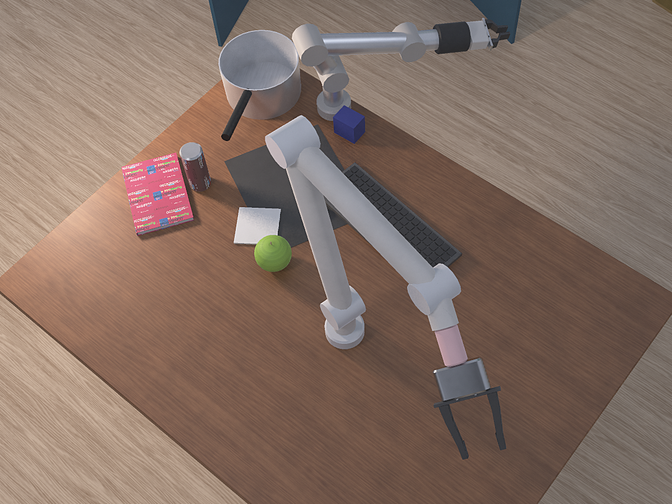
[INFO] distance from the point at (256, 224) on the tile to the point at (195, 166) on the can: 0.6 feet.
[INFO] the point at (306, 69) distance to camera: 11.6 feet.
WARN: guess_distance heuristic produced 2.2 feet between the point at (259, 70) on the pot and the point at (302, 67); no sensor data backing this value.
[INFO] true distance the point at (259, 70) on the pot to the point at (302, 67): 3.8 feet.
